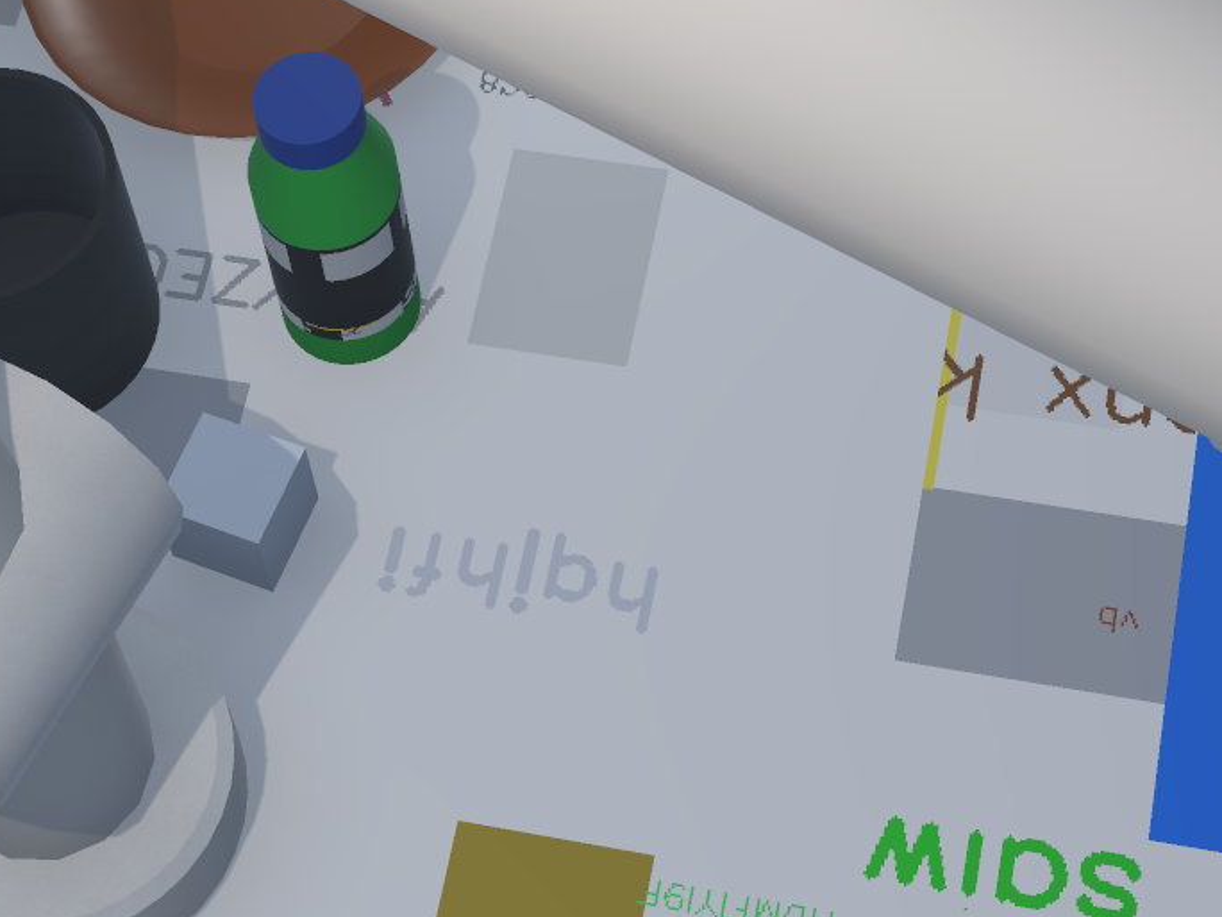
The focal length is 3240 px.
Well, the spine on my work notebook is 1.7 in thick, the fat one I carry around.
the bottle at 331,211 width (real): 1.6 in.
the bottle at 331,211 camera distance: 35.2 in.
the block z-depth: 35.9 in.
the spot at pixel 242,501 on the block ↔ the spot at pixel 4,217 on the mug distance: 5.7 in.
